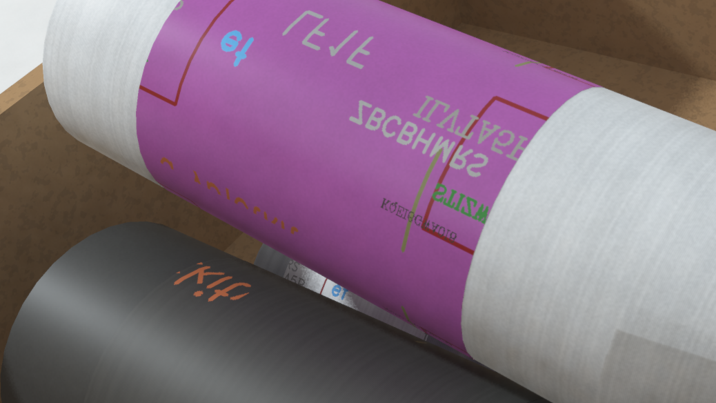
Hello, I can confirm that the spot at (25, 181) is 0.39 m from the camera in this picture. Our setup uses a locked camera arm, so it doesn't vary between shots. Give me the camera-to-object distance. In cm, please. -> 39
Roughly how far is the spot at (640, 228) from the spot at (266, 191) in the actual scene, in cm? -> 9.9
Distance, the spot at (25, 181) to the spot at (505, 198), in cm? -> 20.5
